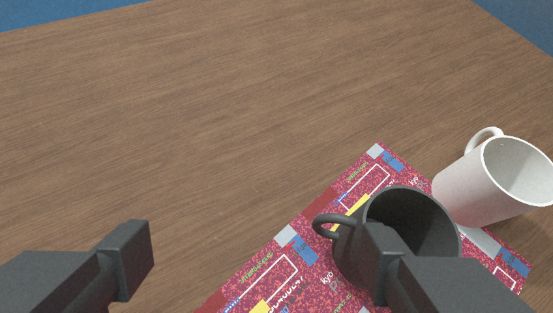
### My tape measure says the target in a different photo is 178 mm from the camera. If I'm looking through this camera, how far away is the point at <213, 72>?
Roughly 453 mm.

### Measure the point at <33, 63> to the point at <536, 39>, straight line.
Roughly 2707 mm.

